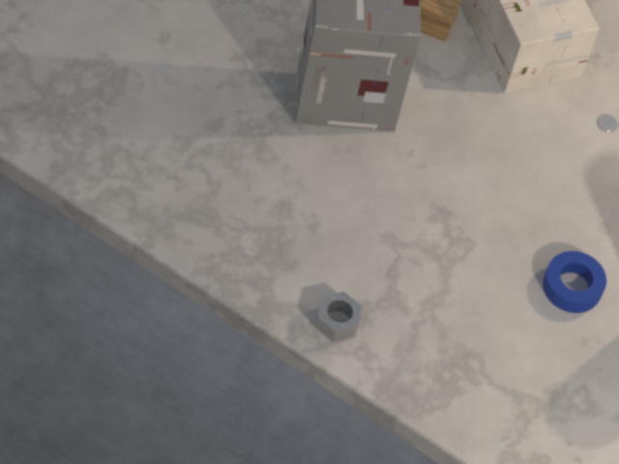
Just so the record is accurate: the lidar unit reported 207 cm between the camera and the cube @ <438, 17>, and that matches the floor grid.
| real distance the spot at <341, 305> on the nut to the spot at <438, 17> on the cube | 35 cm |
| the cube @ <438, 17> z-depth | 207 cm |
